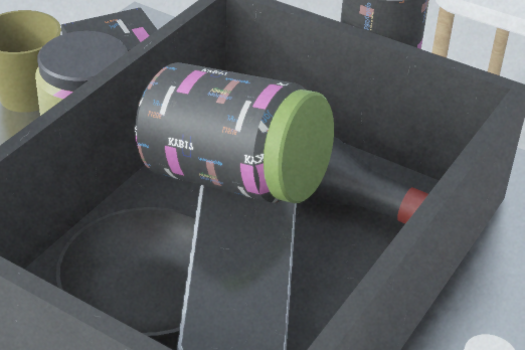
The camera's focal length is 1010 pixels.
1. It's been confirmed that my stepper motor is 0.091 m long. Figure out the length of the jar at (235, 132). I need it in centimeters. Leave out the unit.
14.8
